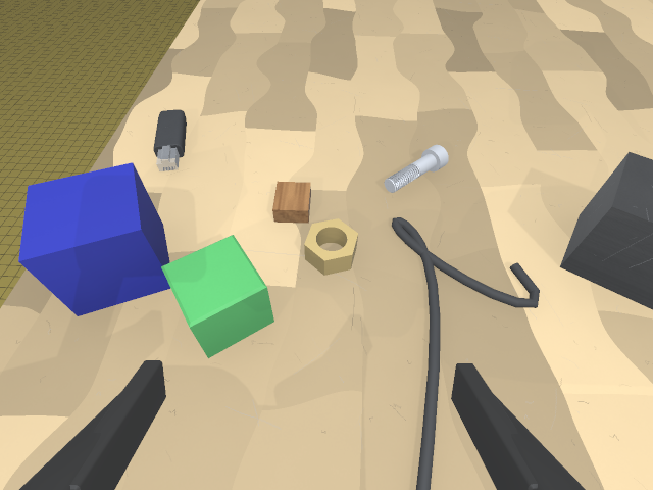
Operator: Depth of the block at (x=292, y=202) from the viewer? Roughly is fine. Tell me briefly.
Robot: Maybe 9 inches.
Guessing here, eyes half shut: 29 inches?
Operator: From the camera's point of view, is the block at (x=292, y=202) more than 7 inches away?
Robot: Yes.
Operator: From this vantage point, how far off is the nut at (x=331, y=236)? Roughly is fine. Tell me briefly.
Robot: 8 inches.
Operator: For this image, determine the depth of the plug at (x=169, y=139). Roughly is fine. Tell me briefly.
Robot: Depth: 10 inches.
